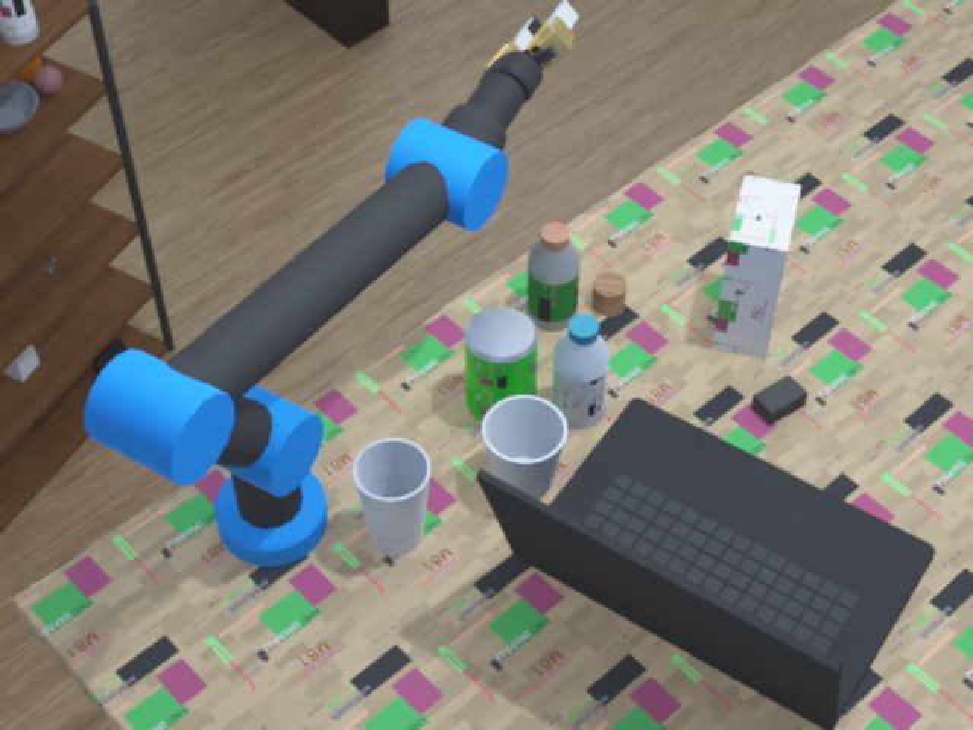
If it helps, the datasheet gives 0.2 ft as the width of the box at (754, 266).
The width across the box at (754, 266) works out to 0.2 ft.
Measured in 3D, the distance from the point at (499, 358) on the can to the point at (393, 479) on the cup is 0.6 ft.
